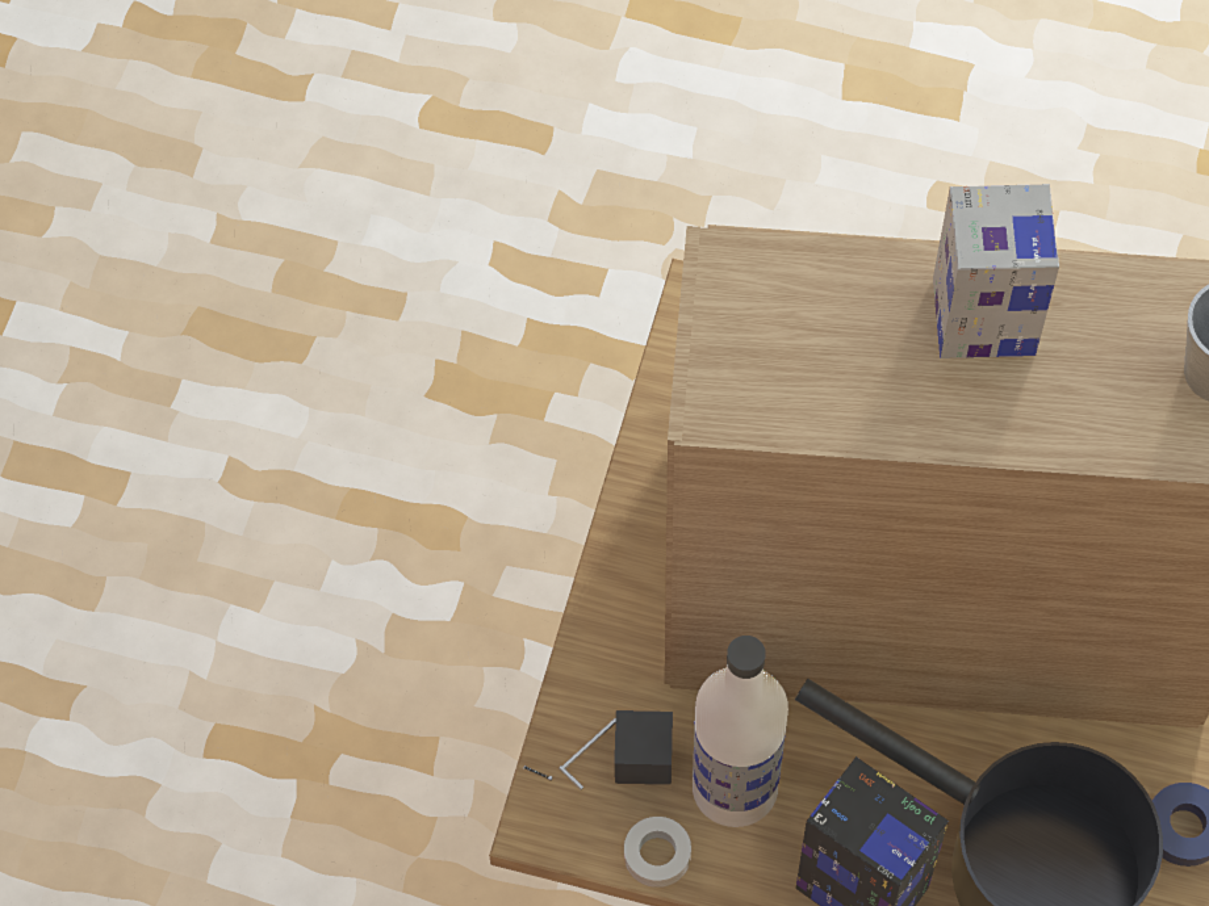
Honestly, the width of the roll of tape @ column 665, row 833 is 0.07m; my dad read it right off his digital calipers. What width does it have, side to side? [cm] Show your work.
True size = 7.0 cm (given)
There's nothing to calculate: the width is 7.0 cm.
